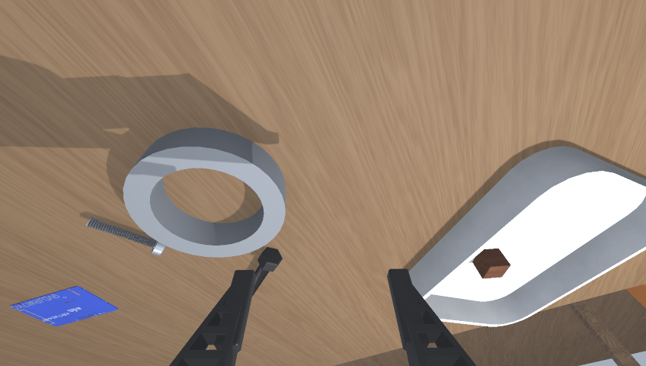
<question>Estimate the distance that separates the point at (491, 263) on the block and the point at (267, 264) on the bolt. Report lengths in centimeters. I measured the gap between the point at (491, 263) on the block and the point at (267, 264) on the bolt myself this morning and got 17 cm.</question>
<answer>17 cm</answer>
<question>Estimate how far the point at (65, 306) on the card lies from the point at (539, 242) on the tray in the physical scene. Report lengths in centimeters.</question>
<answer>39 cm</answer>
